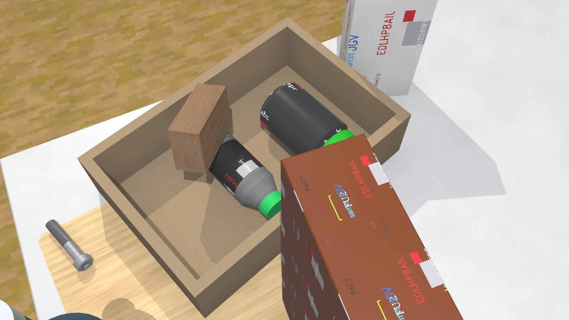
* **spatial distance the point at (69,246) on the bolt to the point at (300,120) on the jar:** 28.4 centimeters
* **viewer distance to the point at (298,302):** 44.4 centimeters
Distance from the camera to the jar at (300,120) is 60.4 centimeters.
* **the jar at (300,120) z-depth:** 60.4 centimeters
